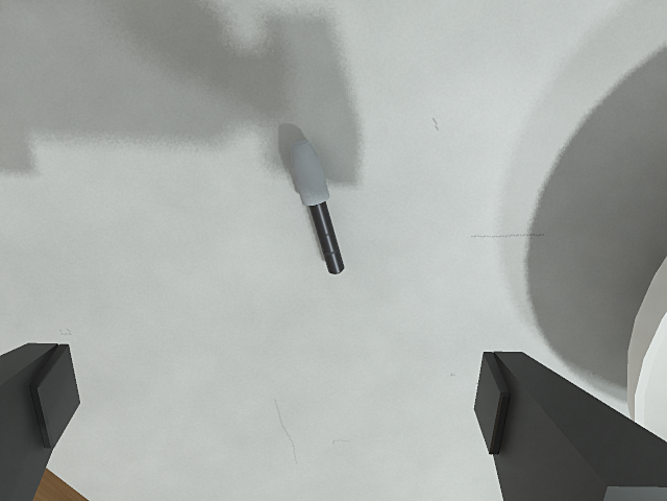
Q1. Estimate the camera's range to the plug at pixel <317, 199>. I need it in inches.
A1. It's 7.9 inches away.

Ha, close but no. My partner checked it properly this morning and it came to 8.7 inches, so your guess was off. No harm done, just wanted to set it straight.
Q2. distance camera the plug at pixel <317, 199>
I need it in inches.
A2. The depth is 8.7 inches.

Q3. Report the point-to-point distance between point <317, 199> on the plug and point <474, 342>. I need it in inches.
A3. Straight line: 4 inches.

